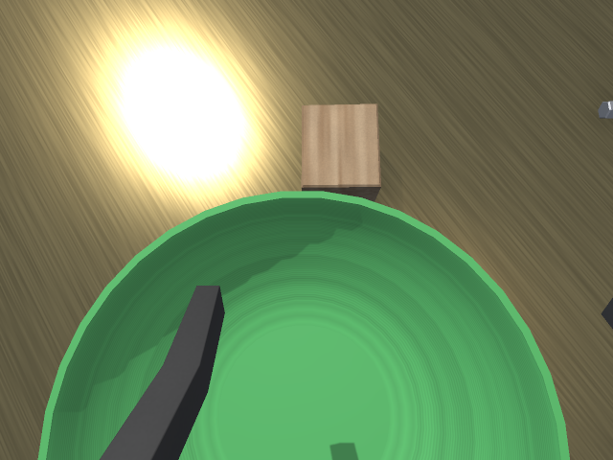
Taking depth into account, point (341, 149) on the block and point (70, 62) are 18 centimetres apart.
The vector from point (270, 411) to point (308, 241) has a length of 8.1 centimetres.
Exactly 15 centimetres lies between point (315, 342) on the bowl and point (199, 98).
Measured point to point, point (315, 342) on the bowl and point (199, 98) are 15 centimetres apart.
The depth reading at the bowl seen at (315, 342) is 18.4 centimetres.
